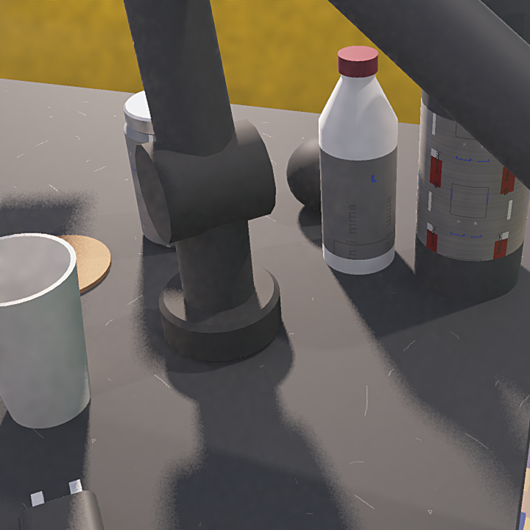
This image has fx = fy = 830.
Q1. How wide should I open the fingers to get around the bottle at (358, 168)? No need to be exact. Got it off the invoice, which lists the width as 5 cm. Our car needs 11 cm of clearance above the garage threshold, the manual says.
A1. 5 cm.

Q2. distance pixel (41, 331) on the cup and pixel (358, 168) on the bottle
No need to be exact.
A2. 22 cm.

